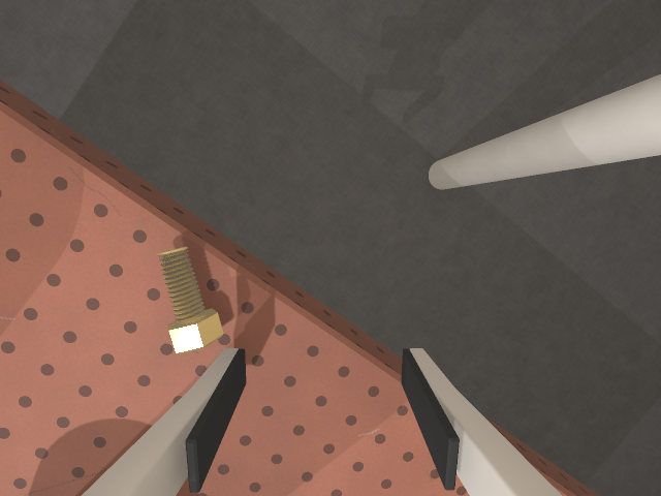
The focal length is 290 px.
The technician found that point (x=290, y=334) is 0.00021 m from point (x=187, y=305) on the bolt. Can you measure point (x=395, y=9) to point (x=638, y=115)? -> 0.743 m
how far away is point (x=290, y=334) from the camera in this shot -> 0.114 m
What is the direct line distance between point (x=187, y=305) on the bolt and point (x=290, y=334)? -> Roughly 0.039 m. The 0.00021 m figure must have the wrong number or unit.
